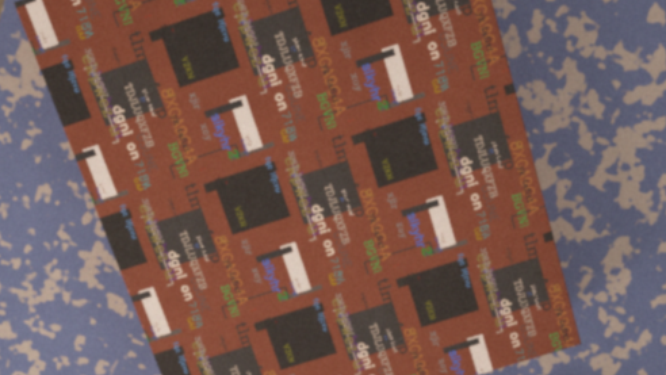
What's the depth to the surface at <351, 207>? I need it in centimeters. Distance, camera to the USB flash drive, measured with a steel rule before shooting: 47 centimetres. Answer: Approximately 26.1 centimetres.
